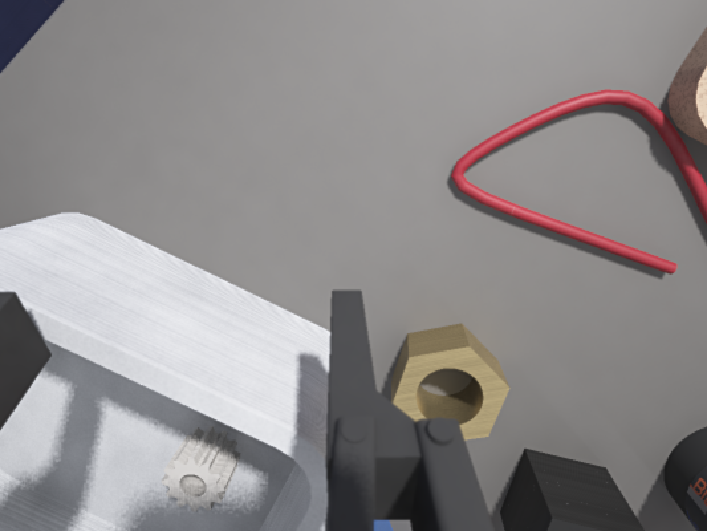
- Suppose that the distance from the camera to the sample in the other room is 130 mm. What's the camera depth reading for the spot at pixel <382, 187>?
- 168 mm
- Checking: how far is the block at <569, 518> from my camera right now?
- 163 mm
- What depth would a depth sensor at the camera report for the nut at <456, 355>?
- 163 mm
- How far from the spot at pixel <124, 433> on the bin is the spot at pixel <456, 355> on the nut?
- 158 mm
